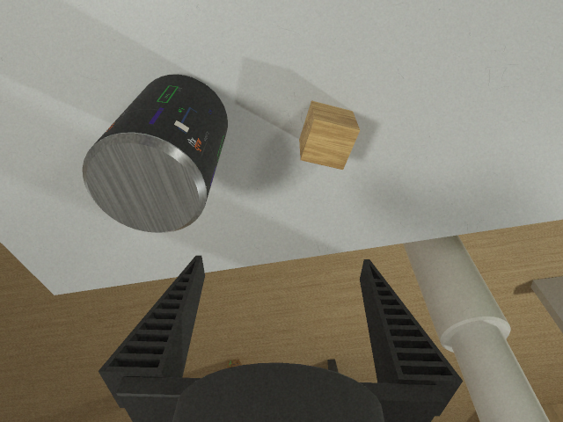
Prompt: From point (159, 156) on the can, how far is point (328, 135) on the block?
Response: 5.1 inches

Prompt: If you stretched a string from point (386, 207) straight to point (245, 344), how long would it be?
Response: 73.7 inches

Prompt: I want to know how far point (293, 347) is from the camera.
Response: 80.5 inches

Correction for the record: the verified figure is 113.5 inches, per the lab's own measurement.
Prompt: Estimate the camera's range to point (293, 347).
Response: 113.5 inches

